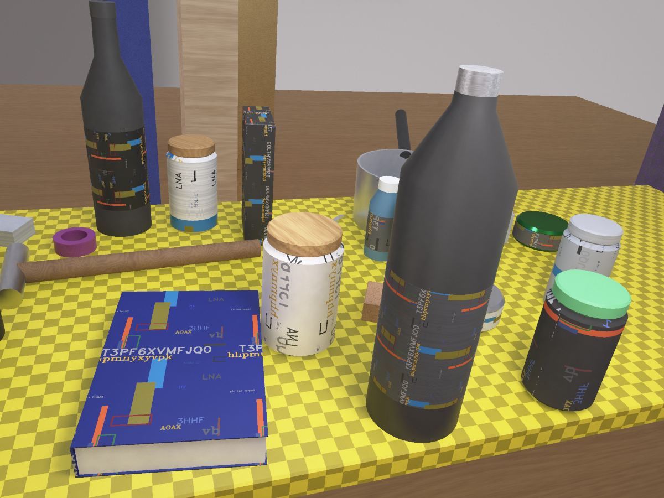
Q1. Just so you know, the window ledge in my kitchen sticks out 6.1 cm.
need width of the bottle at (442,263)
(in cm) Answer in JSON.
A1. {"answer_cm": 8.4}

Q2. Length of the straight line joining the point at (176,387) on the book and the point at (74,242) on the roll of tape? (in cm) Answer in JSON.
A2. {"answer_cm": 33.4}

